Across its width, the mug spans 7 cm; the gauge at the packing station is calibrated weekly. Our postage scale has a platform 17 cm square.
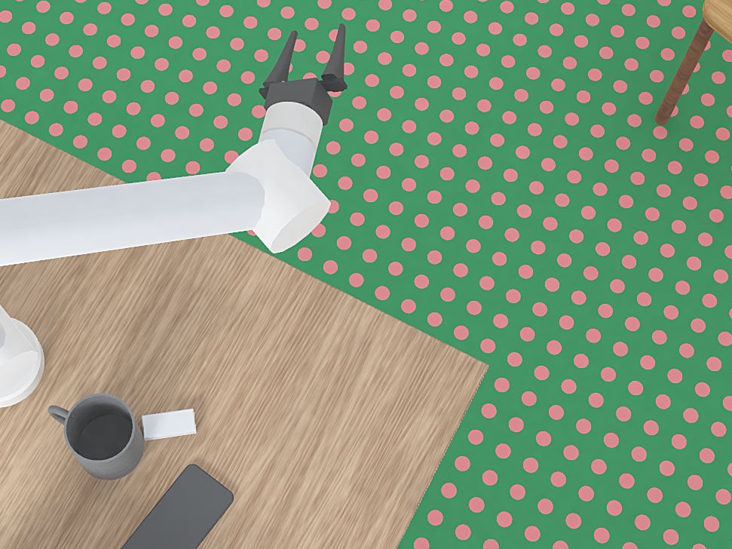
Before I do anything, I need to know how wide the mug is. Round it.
7 cm
